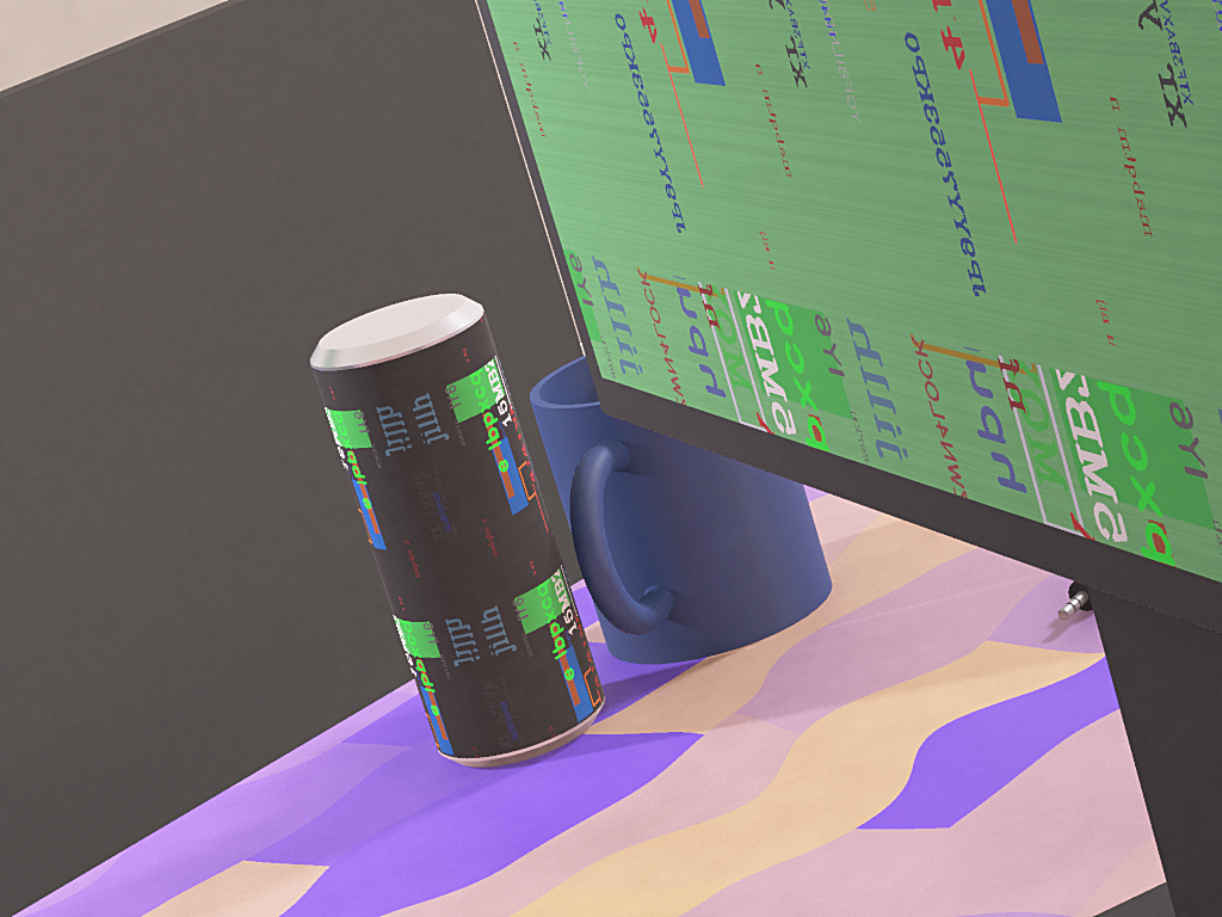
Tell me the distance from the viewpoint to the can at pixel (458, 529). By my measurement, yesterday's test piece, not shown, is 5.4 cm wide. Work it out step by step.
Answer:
Real size ~ 5.3 cm
Edge pixels: (374, 560), (544, 504)
Size in the image = sqrt((544 - 374)**2 + (560 - 504)**2) = 179 px
Focal length ~ 3360 px
Distance = focal length * real size / size in the image = 3360 * 5.3 / 179 = 99.5 cm
